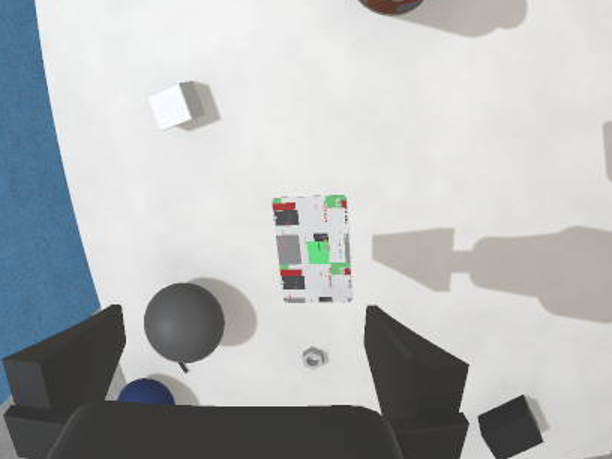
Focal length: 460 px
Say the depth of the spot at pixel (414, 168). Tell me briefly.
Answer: Around 31.1 centimetres.
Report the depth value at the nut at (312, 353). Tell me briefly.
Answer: The depth is 36.7 centimetres.
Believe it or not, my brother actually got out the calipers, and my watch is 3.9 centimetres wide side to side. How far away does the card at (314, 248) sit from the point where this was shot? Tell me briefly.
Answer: Maybe 34.2 centimetres.
